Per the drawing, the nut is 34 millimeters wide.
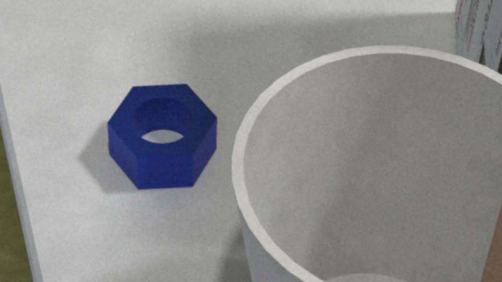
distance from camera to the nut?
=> That's 453 millimeters.
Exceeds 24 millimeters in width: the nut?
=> Yes
